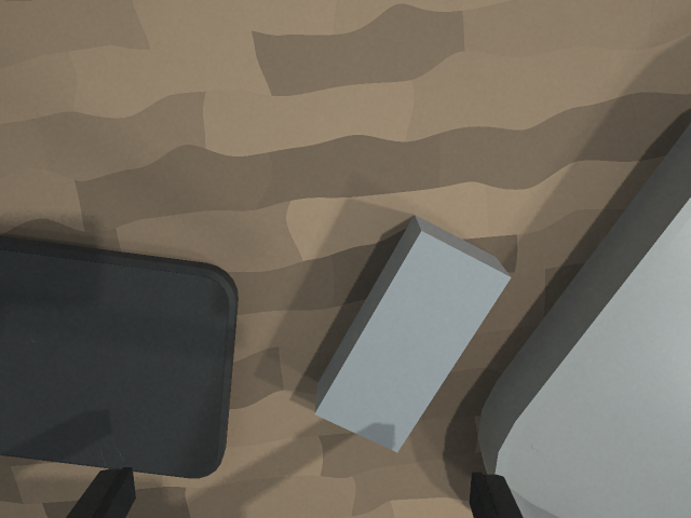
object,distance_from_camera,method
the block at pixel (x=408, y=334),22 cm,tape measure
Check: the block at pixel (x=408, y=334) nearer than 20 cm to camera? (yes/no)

No

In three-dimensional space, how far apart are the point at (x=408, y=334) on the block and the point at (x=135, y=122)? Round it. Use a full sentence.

A straight line from the point at (x=408, y=334) on the block to the point at (x=135, y=122) would be 13 cm long.

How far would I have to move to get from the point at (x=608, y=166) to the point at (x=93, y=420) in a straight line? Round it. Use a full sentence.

The segment joining the point at (x=608, y=166) and the point at (x=93, y=420) has a length of 24 cm.

